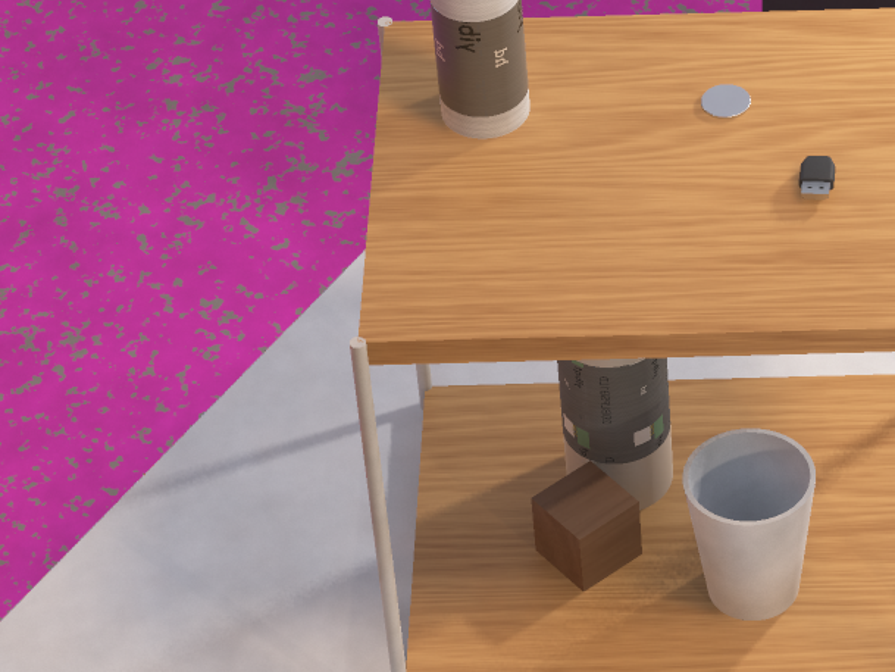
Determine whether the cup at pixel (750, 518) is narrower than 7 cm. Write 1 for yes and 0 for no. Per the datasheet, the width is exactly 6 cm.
1

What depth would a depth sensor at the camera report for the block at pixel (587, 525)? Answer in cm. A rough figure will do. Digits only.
216

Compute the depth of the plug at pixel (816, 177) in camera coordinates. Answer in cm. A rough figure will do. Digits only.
202

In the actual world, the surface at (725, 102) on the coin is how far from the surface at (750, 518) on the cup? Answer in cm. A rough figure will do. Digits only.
24

